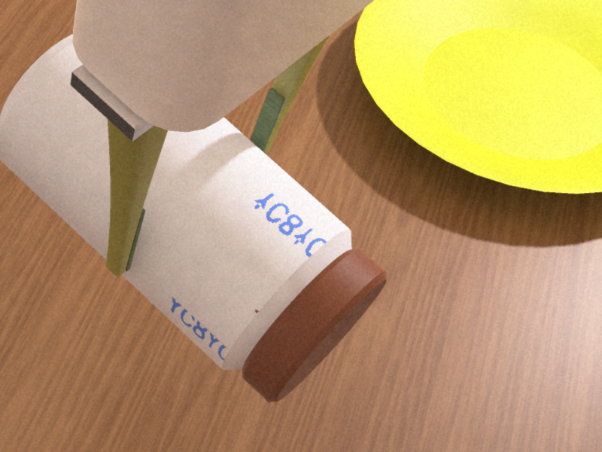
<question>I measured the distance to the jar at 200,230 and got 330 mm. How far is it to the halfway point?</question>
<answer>It works out to 165 mm.</answer>
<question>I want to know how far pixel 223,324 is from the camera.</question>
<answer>The camera is 331 mm from pixel 223,324.</answer>
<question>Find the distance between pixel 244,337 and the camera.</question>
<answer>The camera is 331 mm from pixel 244,337.</answer>
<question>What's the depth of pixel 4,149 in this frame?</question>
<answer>That's 354 mm.</answer>
